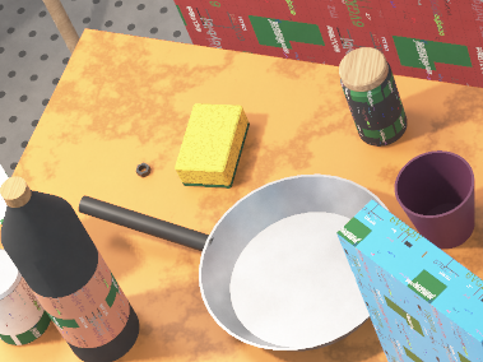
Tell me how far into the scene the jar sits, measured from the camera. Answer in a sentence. Along the camera's viewing axis, the jar is 2.25 meters out.
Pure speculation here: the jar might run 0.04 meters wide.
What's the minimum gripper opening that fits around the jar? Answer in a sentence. The jar measures 0.06 meters across.
